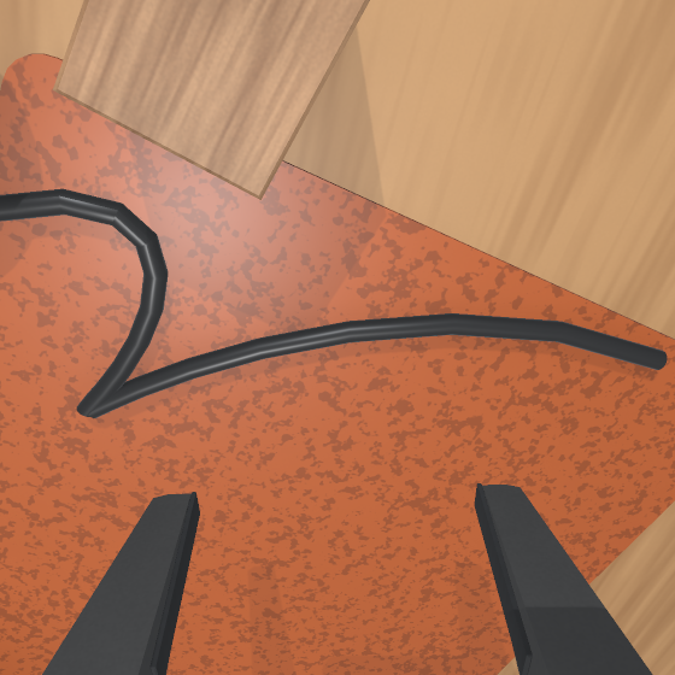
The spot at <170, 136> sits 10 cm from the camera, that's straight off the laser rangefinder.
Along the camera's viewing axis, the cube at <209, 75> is 10 cm out.
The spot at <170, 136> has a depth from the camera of 10 cm.
